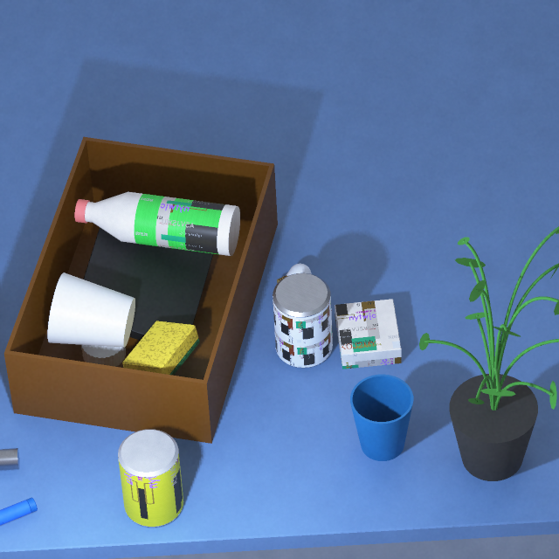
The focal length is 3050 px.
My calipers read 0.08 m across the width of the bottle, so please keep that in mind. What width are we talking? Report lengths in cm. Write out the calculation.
True size = 8.0 cm (from the question)
Answer: 8.0 cm
